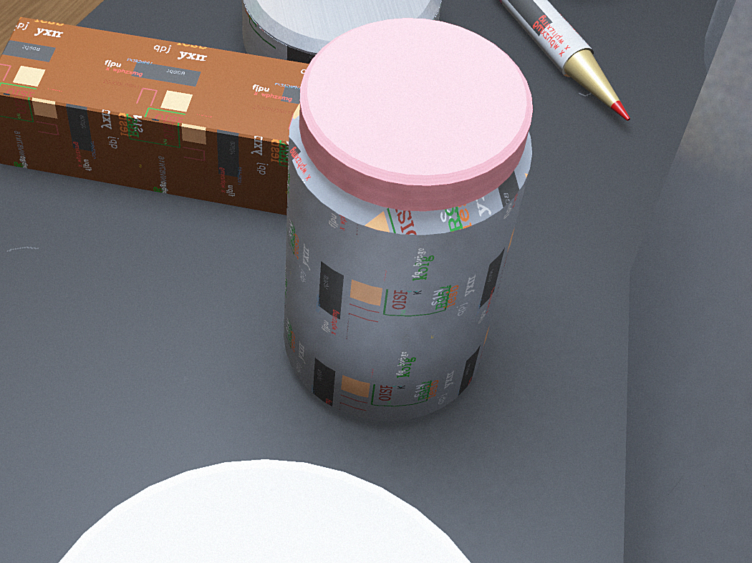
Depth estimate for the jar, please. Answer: About 35.9 centimetres.
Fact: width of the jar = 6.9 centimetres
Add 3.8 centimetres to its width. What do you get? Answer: 10.7 centimetres.
